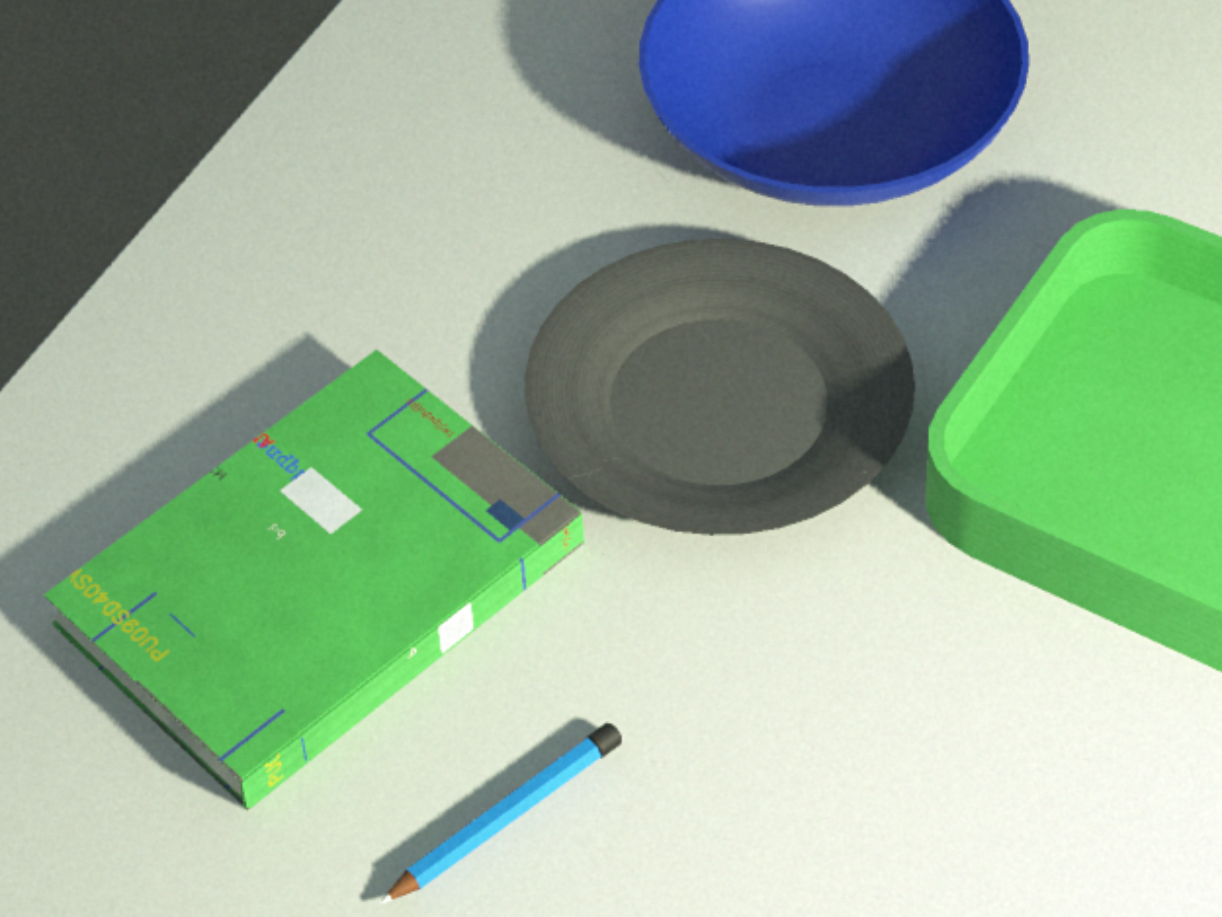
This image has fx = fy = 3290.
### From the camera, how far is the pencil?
118.8 cm.

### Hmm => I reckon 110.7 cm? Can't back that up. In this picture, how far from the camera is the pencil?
118.8 cm.

